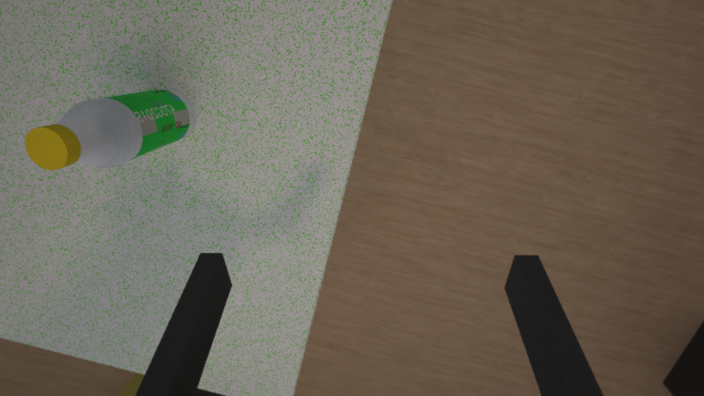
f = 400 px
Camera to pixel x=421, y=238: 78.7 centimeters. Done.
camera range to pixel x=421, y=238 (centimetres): 78.7
